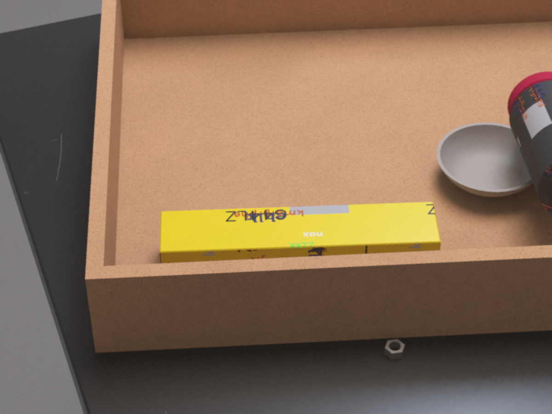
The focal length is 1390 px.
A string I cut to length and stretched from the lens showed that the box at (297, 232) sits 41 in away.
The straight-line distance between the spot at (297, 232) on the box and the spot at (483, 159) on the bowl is 7.9 in.
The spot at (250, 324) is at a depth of 39.2 in.
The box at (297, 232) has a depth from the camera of 41 in.
